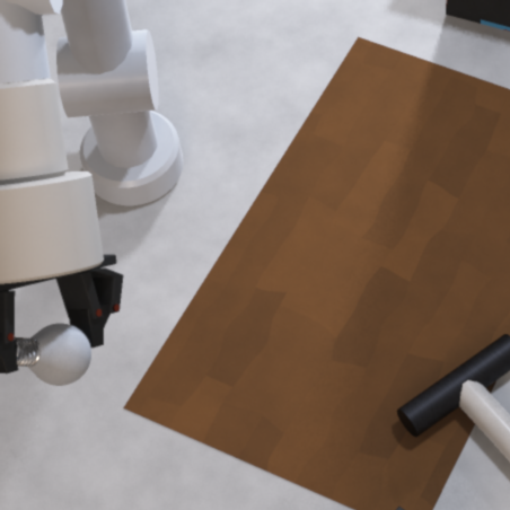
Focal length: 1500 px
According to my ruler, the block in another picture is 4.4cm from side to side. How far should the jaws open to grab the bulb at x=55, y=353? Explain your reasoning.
Depth ≈ 88.8 cm
Edge pixels: (27, 366), (88, 343)
Span in pixels = sqrt((88 - 27)^2 + (366 - 343)^2) = 65 px
True span = depth * span in pixels / focal length = 88.8 * 65 / 1500 = 3.8 cm
